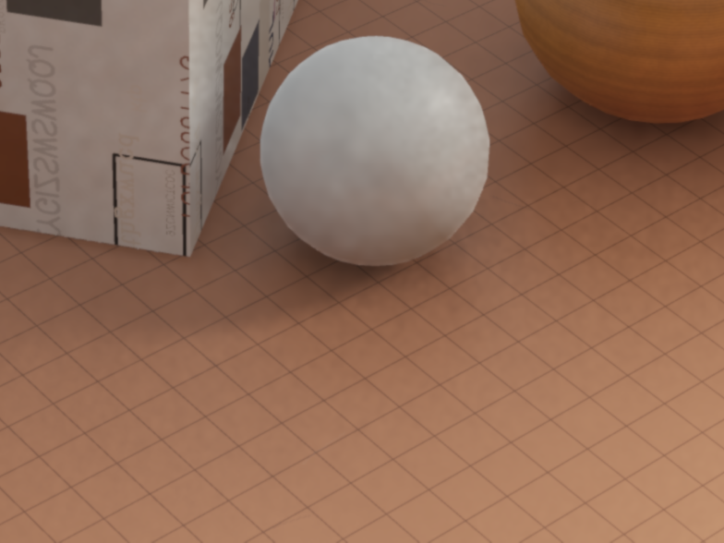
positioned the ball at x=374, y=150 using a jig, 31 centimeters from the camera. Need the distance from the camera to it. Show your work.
Distance from the camera ≈ 31.0 cm, as given
Answer: 31.0 cm
